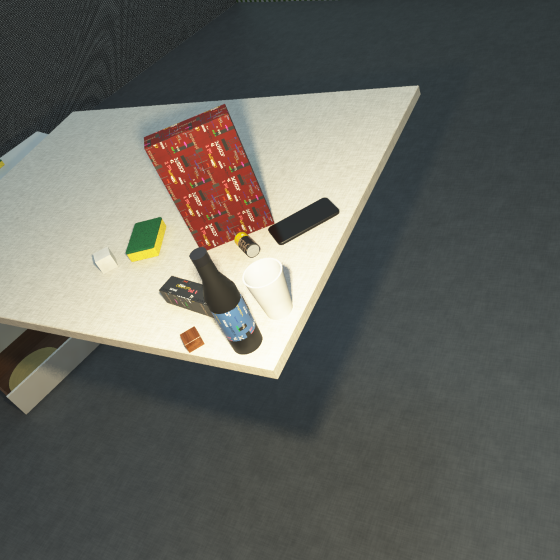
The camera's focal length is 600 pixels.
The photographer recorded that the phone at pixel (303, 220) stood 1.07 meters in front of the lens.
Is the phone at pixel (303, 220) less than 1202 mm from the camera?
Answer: yep
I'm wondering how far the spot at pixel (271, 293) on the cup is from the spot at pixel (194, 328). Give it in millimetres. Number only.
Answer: 151
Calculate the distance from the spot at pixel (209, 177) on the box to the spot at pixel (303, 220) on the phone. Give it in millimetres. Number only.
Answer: 183
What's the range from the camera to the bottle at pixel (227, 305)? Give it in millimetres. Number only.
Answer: 826
